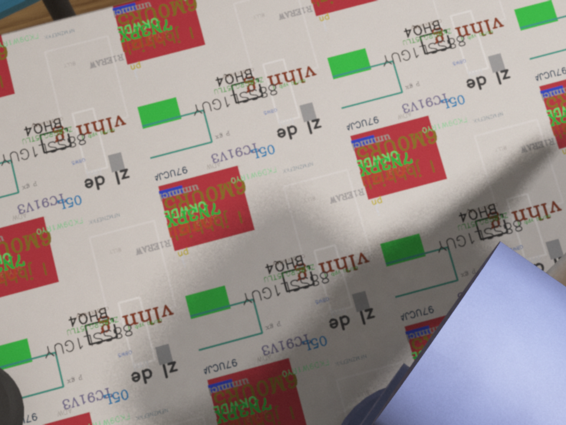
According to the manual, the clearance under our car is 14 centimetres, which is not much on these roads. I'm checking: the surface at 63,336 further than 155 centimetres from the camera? Nope
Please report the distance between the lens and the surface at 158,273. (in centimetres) 103 centimetres
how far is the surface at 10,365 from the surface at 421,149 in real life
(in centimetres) 37 centimetres
